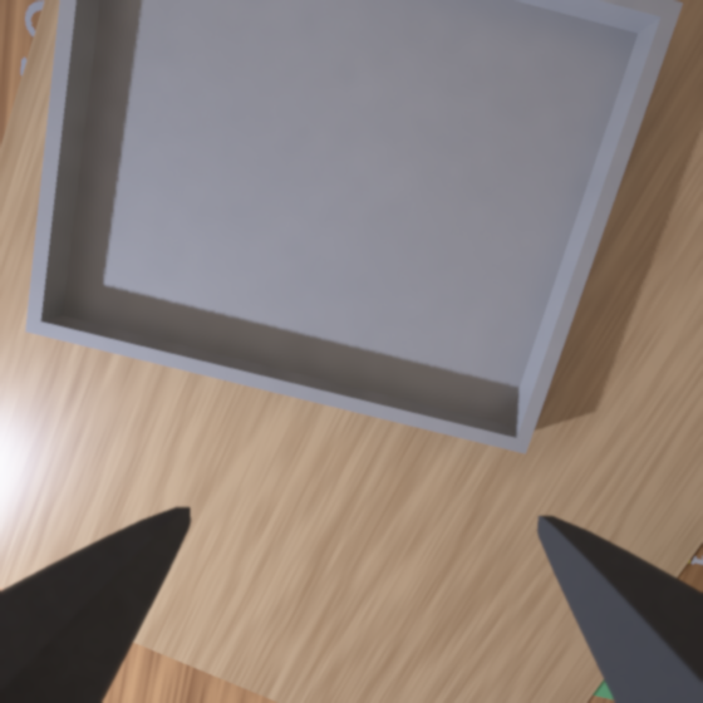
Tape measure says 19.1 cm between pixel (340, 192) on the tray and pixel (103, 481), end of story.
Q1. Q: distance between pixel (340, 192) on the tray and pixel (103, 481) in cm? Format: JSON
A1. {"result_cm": 19.1}

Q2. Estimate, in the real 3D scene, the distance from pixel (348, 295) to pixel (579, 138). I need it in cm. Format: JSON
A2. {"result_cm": 12.1}

